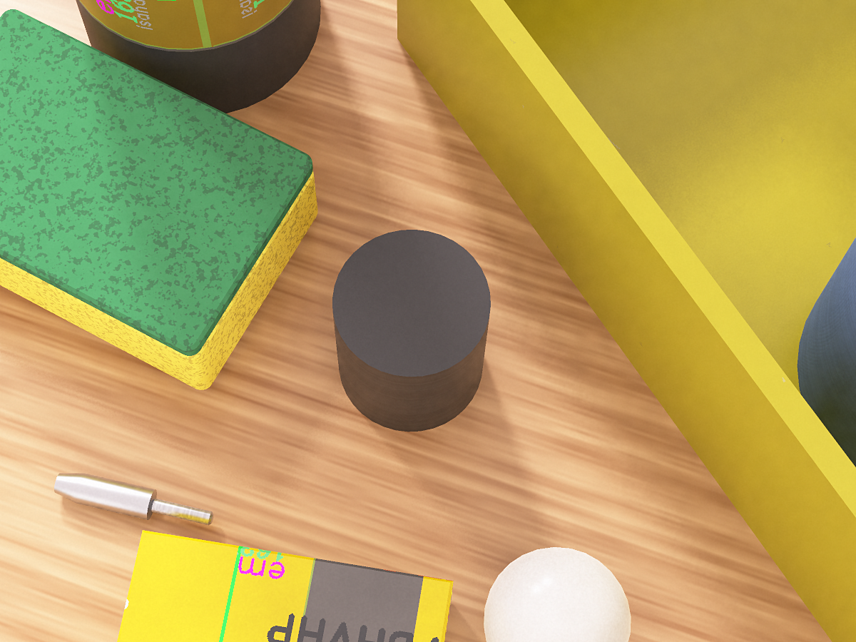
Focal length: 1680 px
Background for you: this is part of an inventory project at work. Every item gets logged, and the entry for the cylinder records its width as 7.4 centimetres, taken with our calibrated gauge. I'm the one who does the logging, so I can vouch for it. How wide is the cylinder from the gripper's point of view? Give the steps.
Real size = 7.4 cm (your figure)
Answer: 7.4 cm
